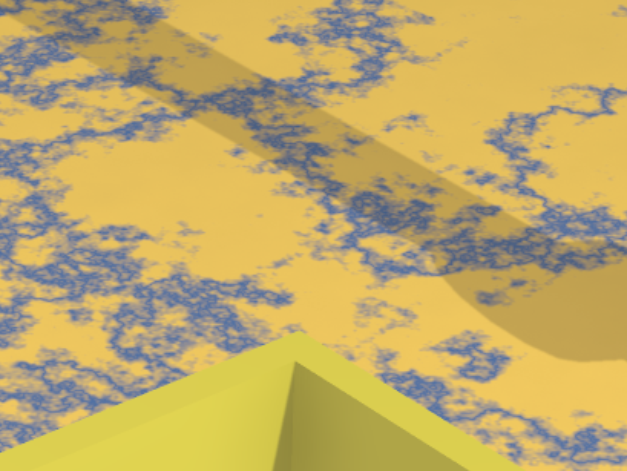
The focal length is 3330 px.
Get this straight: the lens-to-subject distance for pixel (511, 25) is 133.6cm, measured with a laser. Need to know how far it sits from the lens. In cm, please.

The stated value is 133.6cm.

